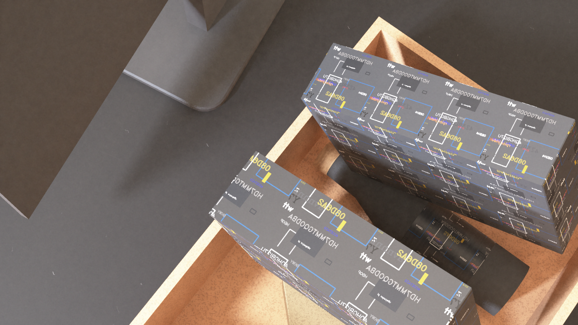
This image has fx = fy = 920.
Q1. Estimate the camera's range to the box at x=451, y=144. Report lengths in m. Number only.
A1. 0.73

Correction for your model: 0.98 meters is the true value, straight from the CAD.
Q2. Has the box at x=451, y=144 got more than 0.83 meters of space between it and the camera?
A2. Yes.

